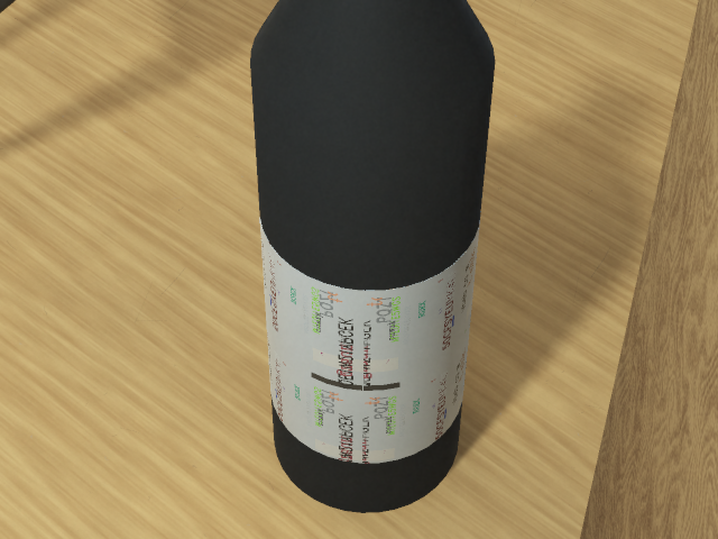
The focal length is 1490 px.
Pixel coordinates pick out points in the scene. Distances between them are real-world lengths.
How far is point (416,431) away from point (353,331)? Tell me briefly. Looks like 7.9 centimetres.
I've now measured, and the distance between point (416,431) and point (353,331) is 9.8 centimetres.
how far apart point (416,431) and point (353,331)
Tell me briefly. Using the given value, 9.8 centimetres.
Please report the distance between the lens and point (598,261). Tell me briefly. The camera is 97.6 centimetres from point (598,261).
